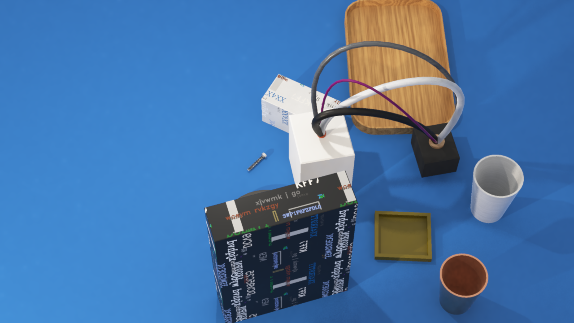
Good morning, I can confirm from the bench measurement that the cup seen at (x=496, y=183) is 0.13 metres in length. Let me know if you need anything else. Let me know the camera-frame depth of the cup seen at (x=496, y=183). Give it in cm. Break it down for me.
Actual span = 13.0 cm (given)
Opposite edges: (472, 214), (510, 158)
Span in pixels = √((510 - 472)² + (214 - 158)²) = 68 px
Focal length ≈ 1010 px
Distance = focal length × actual span / span in pixels = 1010 × 13.0 / 68 = 193.1 cm
